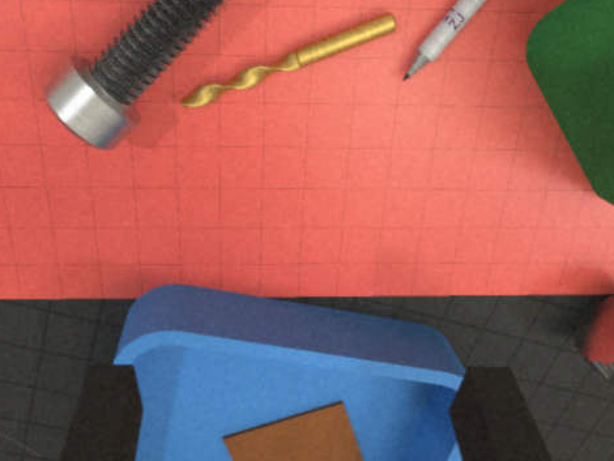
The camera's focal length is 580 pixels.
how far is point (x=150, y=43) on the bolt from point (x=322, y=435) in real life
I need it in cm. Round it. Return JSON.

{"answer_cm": 20}

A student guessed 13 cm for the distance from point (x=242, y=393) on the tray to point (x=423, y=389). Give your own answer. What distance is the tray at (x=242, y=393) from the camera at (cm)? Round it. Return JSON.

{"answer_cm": 27}

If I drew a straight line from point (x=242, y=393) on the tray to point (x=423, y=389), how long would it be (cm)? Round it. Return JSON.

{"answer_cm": 9}

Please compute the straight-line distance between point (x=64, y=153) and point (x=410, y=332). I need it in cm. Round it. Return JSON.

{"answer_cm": 16}

